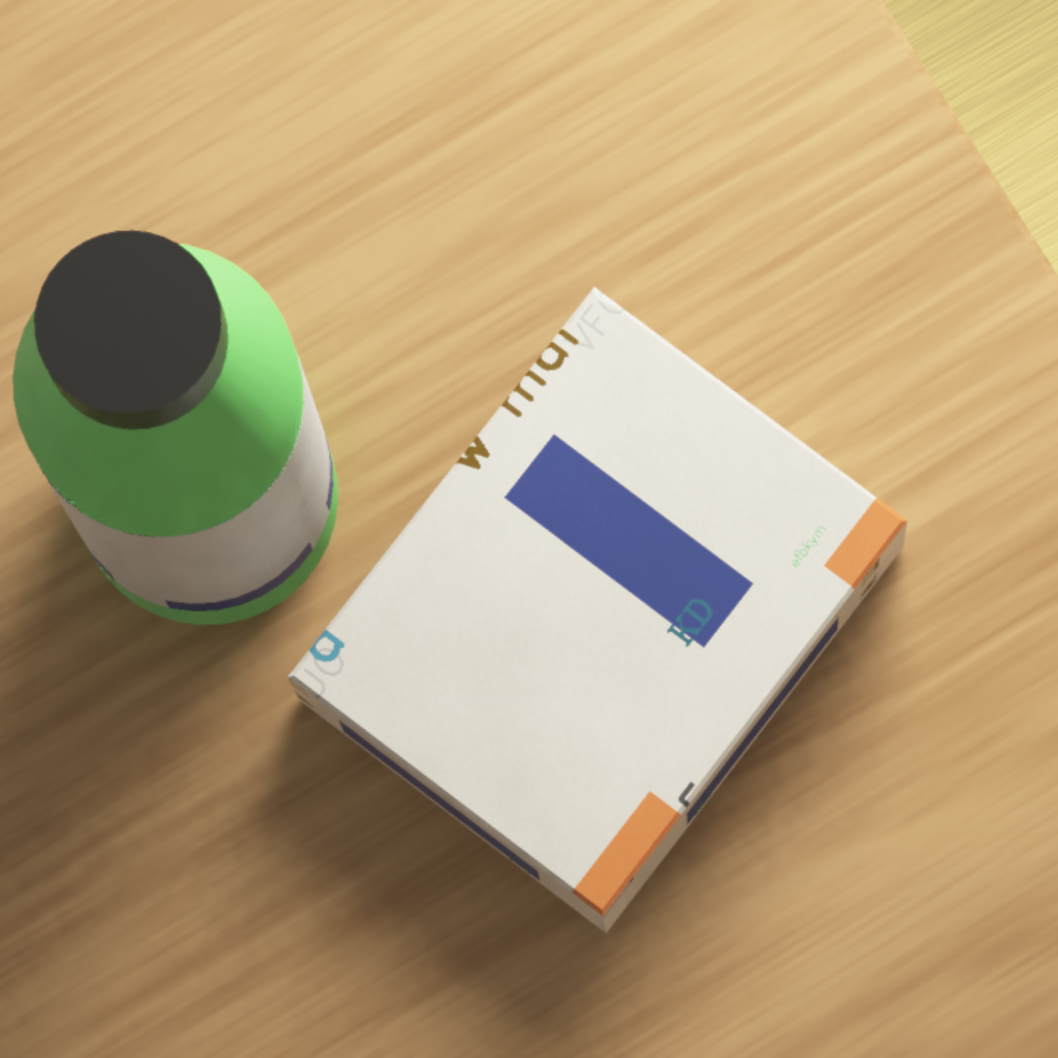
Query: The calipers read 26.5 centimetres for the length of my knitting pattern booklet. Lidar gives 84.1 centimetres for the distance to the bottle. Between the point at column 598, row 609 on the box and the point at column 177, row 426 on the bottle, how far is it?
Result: 10.7 centimetres
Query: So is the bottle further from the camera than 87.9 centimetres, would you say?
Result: no
